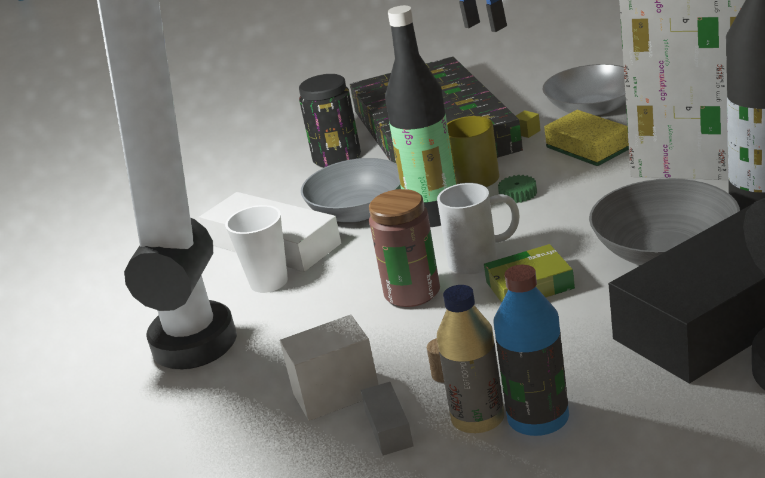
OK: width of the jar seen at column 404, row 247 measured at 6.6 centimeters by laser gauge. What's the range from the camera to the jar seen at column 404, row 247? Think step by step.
True size ≈ 6.6 cm (given)
Edge pixels: (375, 253), (432, 243)
Apparent size = √((432 − 375)² + (253 − 243)²) = 58 px
Focal length ≈ 1140 px
Distance from the camera = focal length × true size / apparent size = 1140 × 6.6 / 58 = 129.7 cm
